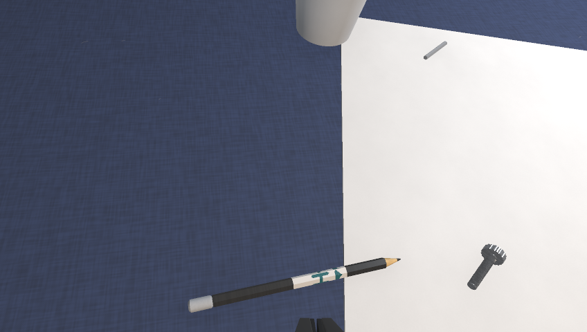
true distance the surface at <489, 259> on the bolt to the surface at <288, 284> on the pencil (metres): 0.132
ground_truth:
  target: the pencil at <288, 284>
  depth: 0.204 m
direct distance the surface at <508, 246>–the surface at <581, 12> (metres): 0.361
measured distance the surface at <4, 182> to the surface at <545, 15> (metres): 0.538
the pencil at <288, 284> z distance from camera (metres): 0.204
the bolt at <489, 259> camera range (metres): 0.224
